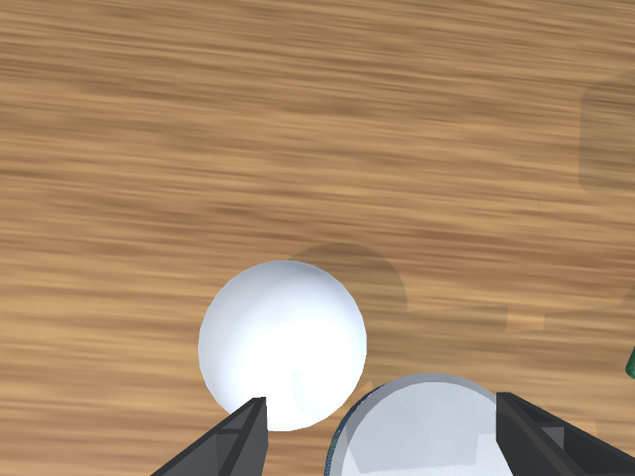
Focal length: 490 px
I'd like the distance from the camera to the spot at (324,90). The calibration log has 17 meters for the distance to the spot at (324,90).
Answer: It looks closer to 0.285 meters, so I'd double-check that 17 meters.
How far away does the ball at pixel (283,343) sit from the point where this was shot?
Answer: 0.167 meters
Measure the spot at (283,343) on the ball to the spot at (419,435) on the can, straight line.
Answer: 0.069 meters
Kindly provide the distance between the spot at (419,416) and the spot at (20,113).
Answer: 0.252 meters
